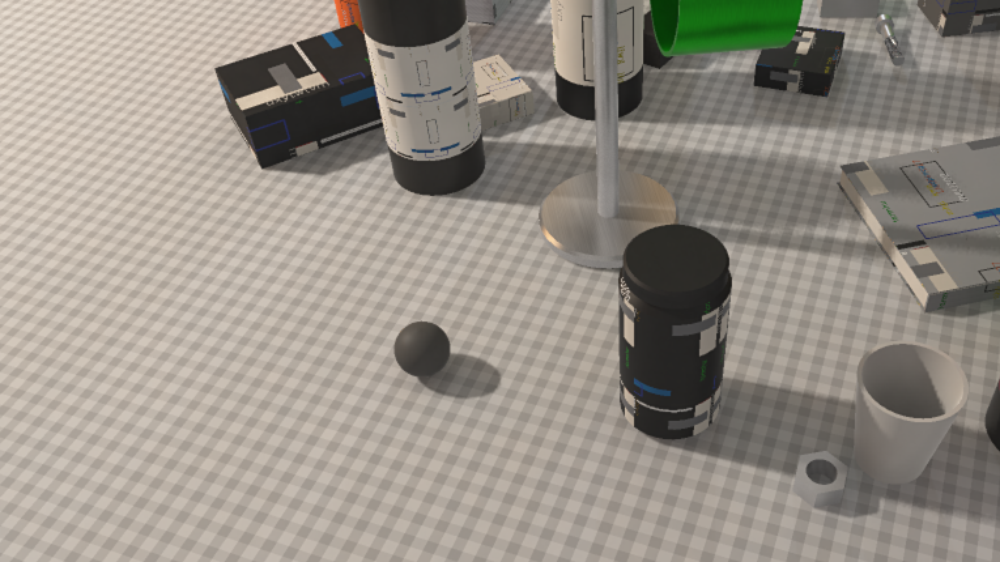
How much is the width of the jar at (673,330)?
It's about 0.069 m across.
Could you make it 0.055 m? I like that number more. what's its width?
Probably around 0.069 m.
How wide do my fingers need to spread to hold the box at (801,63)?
Just about 0.075 m.
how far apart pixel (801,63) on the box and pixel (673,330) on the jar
About 0.485 m.
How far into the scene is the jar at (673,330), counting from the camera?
Somewhere near 0.643 m.
